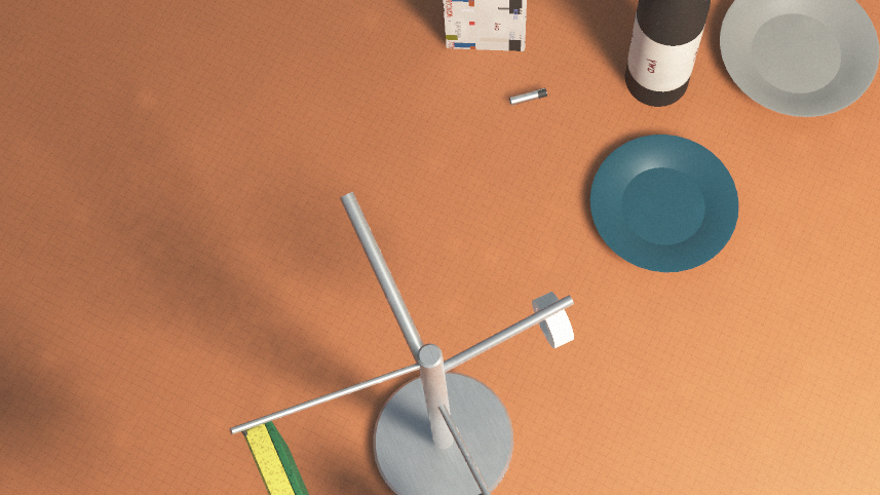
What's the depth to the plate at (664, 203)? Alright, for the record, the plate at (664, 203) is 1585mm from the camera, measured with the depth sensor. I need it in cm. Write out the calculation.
Distance ~ 158.5 cm (given)
There's nothing to calculate: the depth is 158.5 cm.
